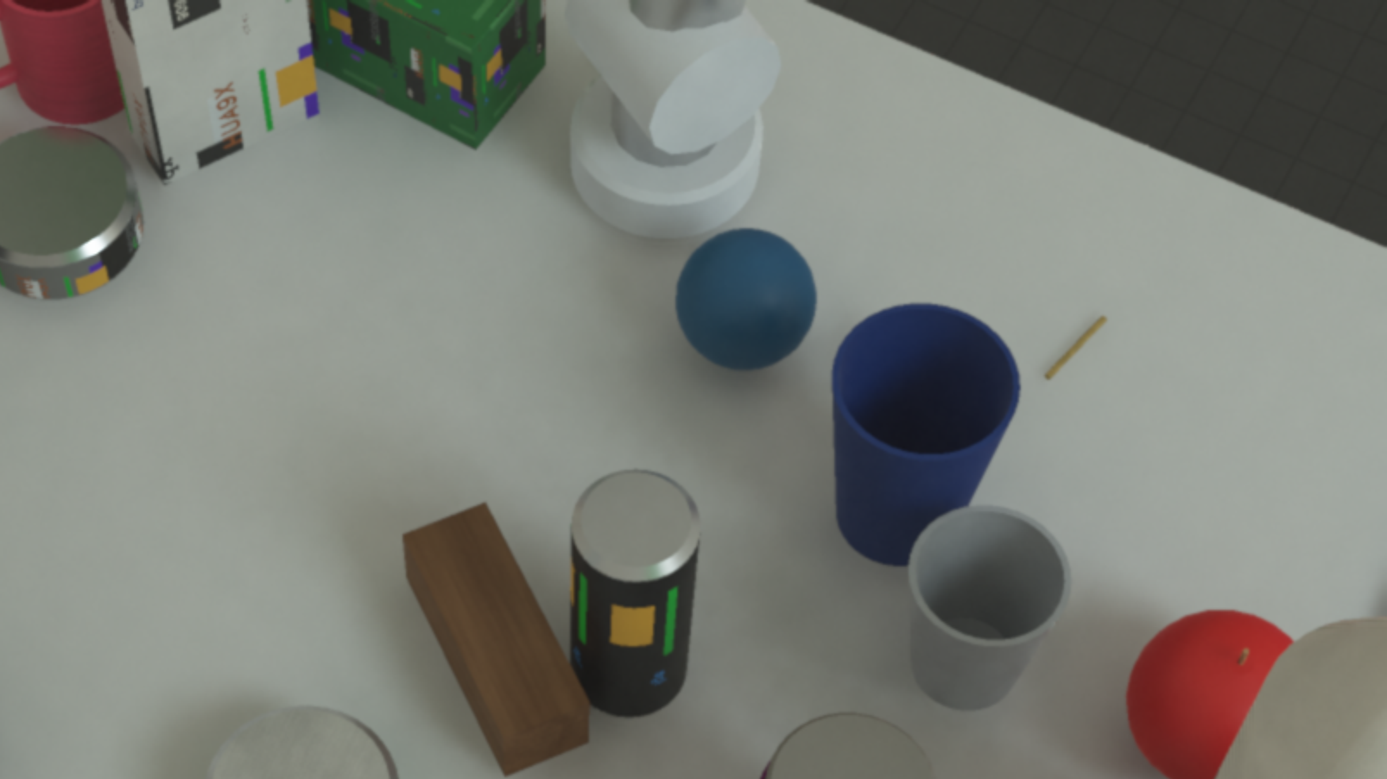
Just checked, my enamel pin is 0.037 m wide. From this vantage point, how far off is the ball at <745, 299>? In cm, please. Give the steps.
True size ≈ 6.5 cm
Edges: (676, 299), (816, 299)
Apparent size = 816 - 676 = 140 px
Focal length ≈ 2710 px
Depth = focal length · true size / apparent size = 2710 · 6.5 / 140 = 125.8 cm
